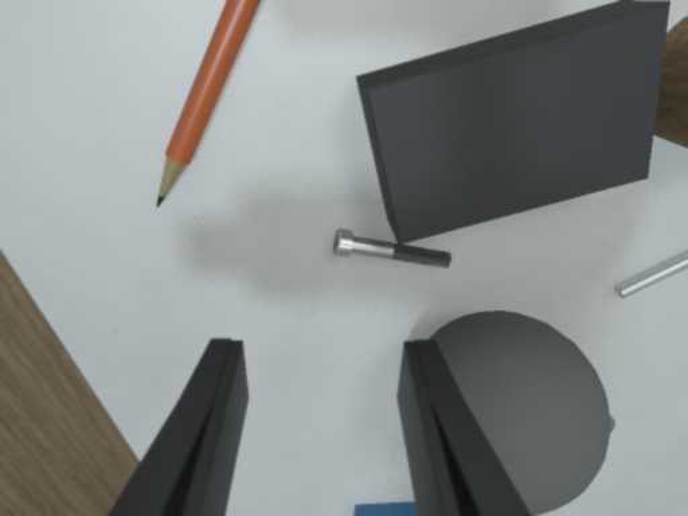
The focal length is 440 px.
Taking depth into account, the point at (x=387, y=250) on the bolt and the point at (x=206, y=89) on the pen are 7.2 cm apart.
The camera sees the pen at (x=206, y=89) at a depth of 11.4 cm.
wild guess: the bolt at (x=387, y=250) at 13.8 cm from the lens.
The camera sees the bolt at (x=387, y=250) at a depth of 14.4 cm.
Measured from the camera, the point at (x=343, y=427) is 19.9 cm away.
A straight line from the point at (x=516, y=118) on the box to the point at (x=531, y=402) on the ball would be 7.6 cm long.
